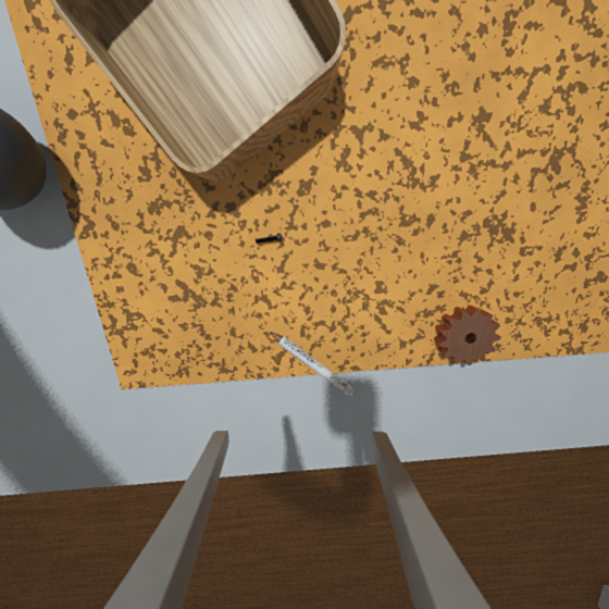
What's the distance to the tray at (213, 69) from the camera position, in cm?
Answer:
18.8
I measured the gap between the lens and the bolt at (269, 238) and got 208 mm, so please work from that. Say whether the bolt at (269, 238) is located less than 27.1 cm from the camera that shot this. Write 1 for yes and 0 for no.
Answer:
1
